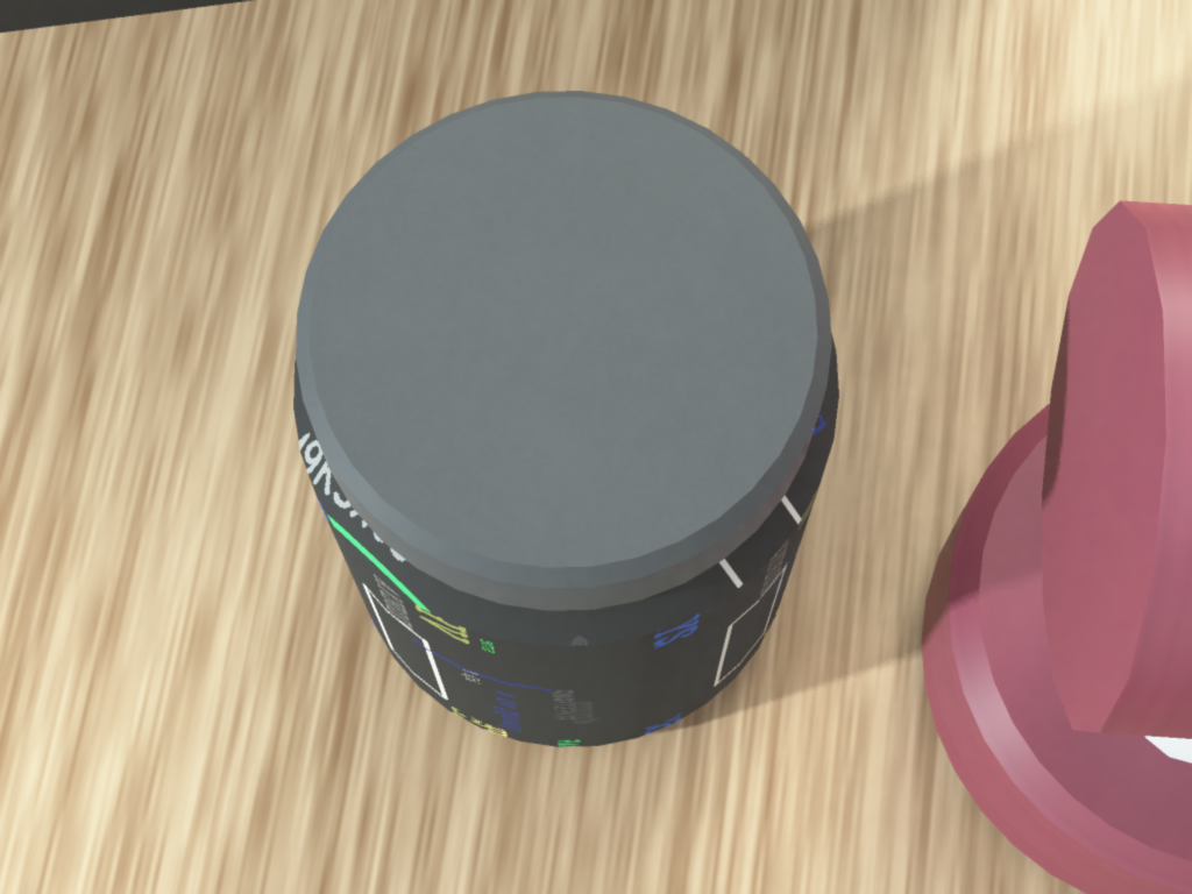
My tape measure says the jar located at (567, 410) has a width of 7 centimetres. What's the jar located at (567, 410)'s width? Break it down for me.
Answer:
True span = 7.0 cm (given)
So the width is 7.0 cm.
